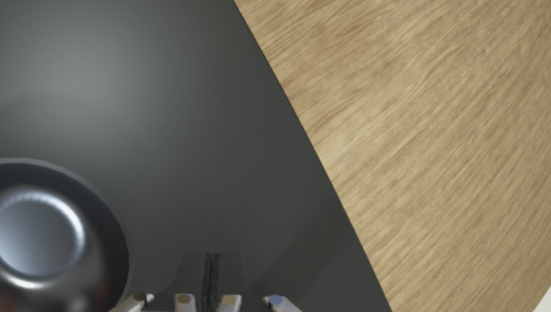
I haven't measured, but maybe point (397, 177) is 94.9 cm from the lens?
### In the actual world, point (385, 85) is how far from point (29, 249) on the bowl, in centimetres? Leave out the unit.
128.1

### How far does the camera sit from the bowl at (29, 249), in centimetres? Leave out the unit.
20.5

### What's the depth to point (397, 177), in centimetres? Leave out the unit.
147.8

